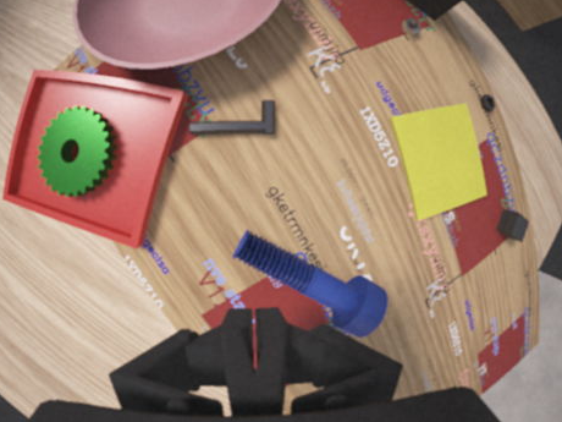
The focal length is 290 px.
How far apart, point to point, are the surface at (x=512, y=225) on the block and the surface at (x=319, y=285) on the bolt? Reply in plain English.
Close to 180mm.
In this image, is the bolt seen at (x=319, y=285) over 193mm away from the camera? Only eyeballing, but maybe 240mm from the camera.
no
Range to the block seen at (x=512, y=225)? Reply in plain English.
191mm.
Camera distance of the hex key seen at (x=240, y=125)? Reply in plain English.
171mm, roughly.
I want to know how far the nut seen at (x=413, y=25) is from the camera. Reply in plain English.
Its depth is about 179mm.
